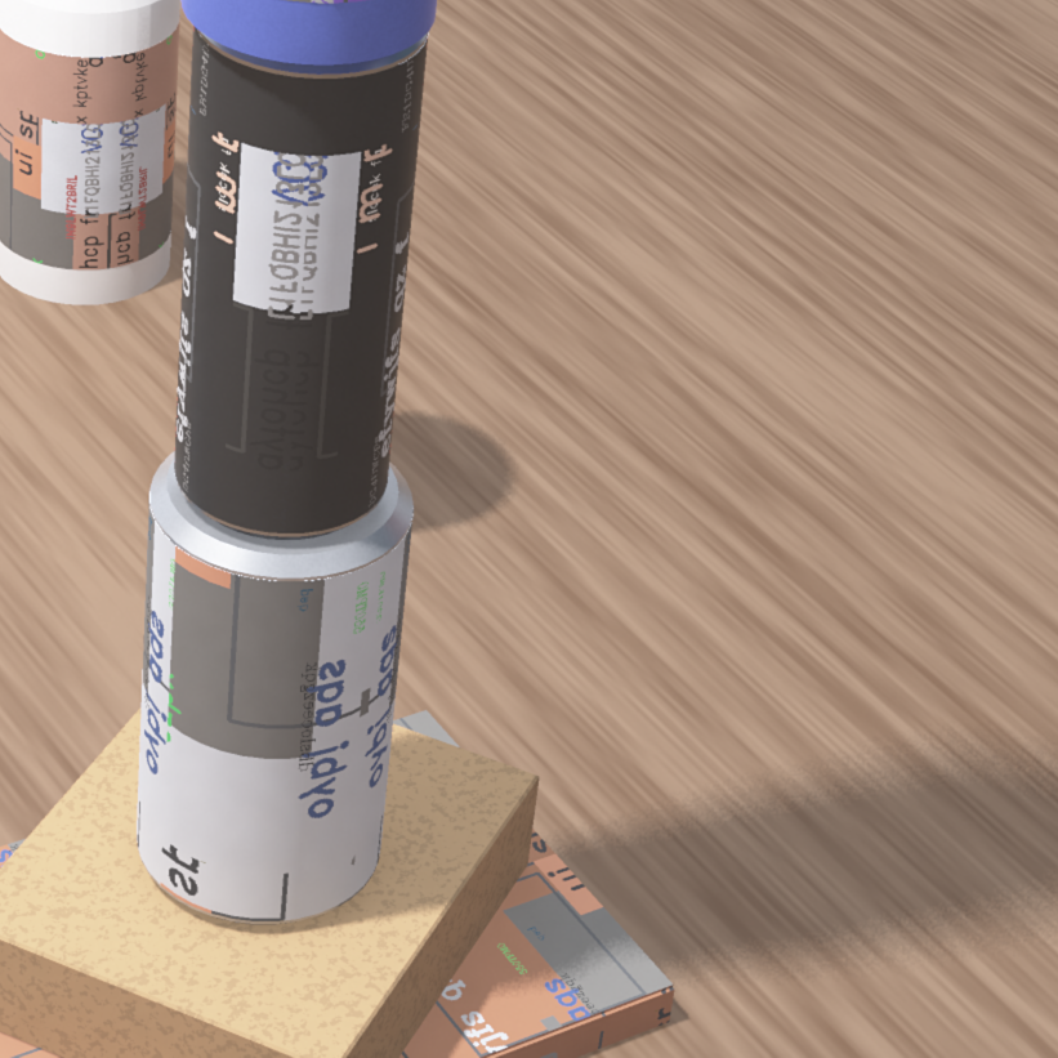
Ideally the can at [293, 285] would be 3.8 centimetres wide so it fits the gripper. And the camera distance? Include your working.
Physical size ≈ 5.2 cm
Opposite edges: (182, 279), (403, 289)
Size in pixels = sqrt((403 - 182)^2 + (289 - 279)^2) = 221 px
Focal length ≈ 3260 px
Distance from the camera = focal length * physical size / size in pixels = 3260 * 5.2 / 221 = 76.7 cm
